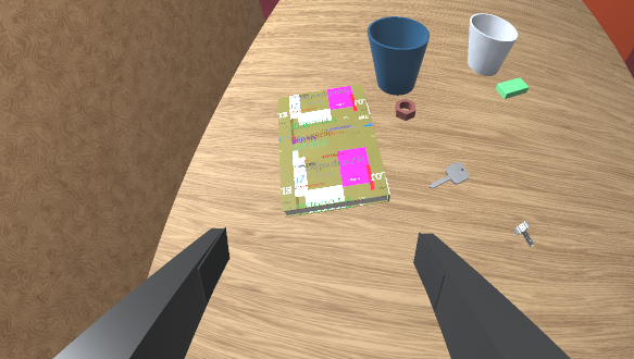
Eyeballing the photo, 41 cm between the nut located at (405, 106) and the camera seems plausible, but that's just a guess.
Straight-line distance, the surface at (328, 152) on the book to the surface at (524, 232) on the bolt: 24.6 cm.
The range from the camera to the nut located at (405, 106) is 39.5 cm.
